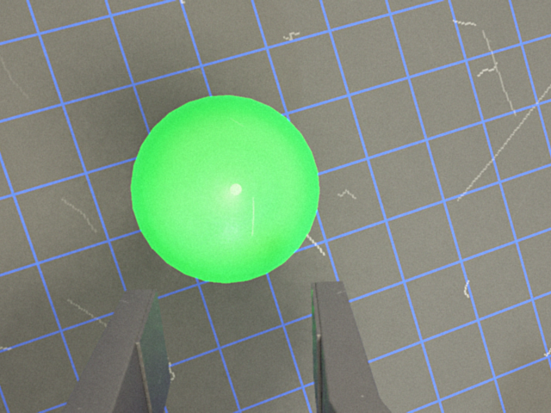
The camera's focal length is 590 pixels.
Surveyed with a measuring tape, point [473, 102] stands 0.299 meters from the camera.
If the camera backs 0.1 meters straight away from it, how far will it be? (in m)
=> 0.399 meters.
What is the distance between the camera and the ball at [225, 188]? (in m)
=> 0.204 meters.
